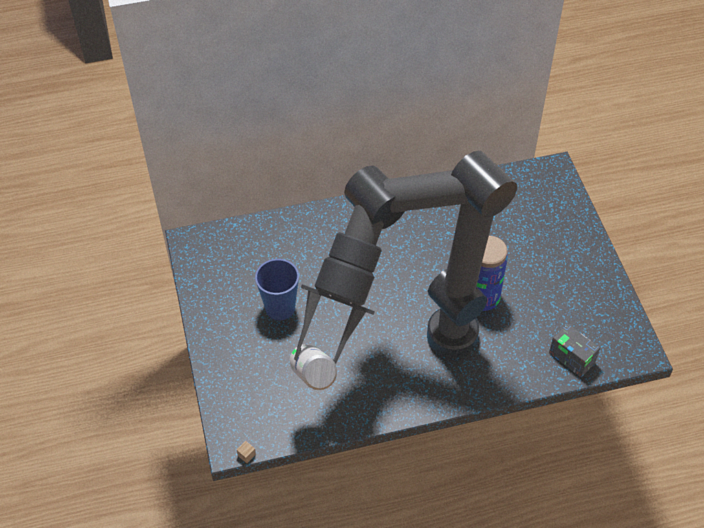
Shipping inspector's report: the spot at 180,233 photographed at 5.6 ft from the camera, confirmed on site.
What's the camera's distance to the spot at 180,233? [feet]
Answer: That's given as 5.6 ft.
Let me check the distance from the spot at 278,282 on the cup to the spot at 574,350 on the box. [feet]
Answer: 1.4 ft
